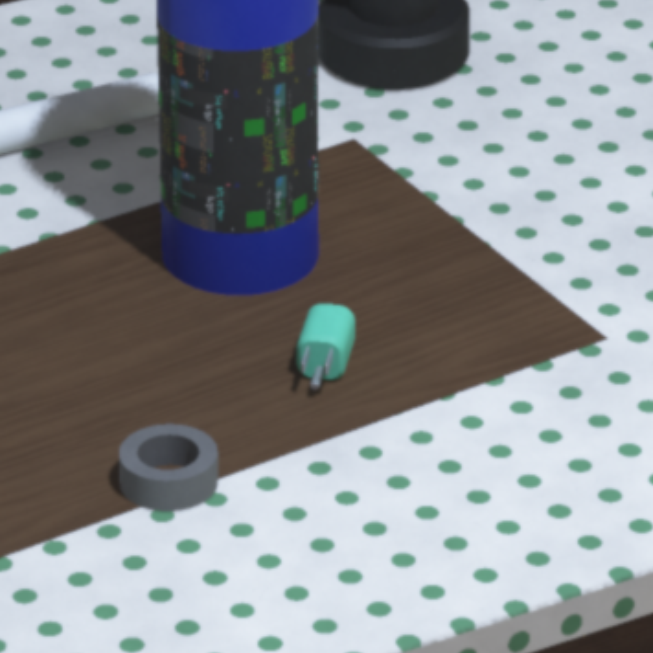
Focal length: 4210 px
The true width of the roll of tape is 0.05 meters.
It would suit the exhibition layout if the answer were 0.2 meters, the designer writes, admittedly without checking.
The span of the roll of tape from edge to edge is 0.05 meters.
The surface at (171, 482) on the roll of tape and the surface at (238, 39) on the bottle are 0.25 meters apart.
